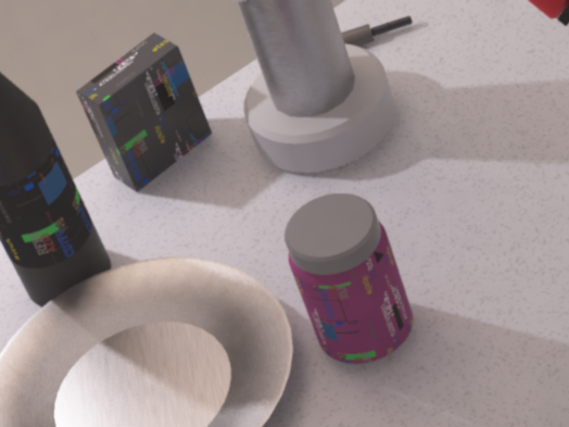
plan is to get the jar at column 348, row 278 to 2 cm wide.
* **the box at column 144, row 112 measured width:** 8 cm
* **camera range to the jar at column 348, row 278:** 117 cm
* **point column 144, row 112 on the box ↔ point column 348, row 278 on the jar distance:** 26 cm
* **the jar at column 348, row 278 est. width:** 6 cm
